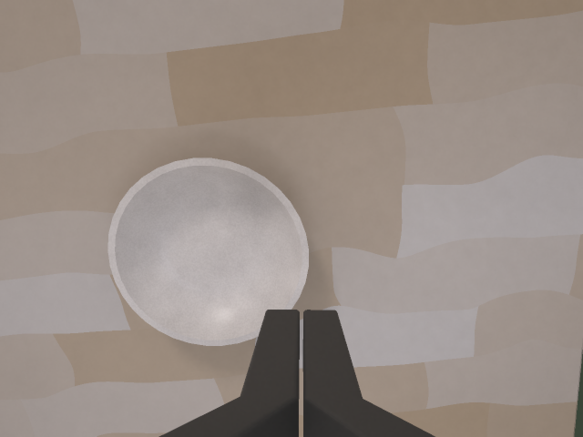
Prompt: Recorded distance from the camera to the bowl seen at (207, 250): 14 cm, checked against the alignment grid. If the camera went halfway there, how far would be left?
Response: 7 cm

